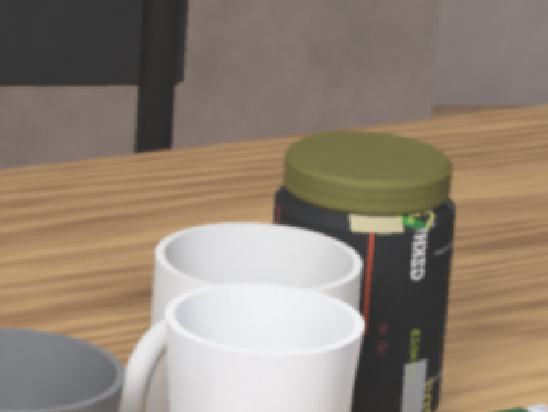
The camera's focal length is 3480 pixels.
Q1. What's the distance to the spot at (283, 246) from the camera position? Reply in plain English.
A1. Roughly 1.36 m.

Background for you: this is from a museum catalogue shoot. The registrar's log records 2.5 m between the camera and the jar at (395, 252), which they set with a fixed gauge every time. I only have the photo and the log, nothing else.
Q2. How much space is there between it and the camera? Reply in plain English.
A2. The camera is 2.5 m from the jar at (395, 252).

